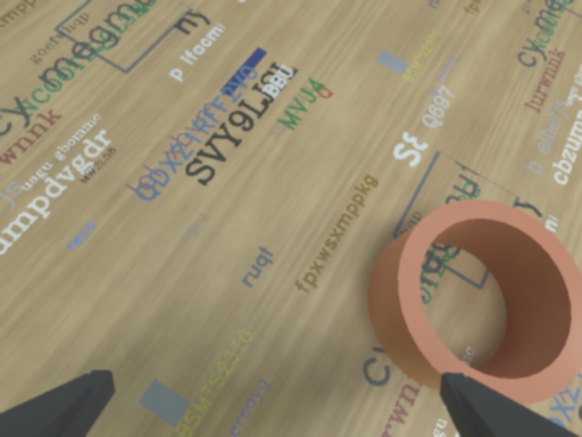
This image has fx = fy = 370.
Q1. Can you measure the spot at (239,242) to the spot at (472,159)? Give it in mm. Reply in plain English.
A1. Roughly 171 millimetres.

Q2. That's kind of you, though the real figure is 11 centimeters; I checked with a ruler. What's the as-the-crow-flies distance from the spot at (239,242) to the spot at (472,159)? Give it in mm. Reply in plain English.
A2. Straight line: 110 millimetres.

